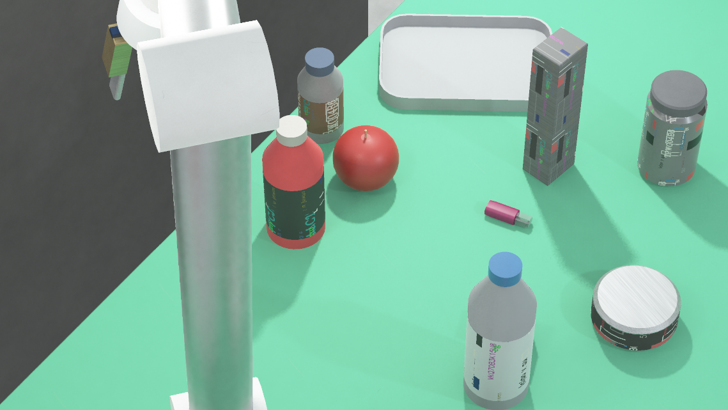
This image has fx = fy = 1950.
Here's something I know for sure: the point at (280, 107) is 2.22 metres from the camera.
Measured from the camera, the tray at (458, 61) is 1.74 metres away.
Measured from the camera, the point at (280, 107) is 2.22 metres away.
